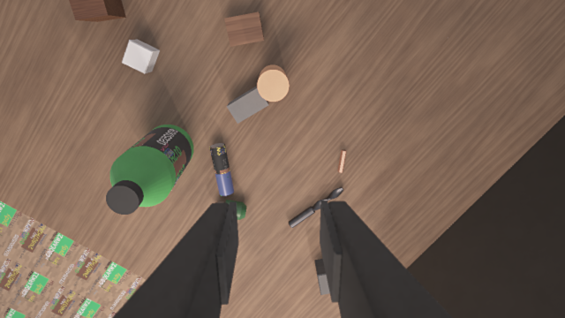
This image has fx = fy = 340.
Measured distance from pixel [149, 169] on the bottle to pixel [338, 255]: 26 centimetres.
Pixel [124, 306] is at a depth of 4.7 centimetres.
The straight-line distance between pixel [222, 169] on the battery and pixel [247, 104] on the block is 8.2 centimetres.
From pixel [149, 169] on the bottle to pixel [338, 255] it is 26 centimetres.
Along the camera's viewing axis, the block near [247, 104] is 36.4 centimetres out.
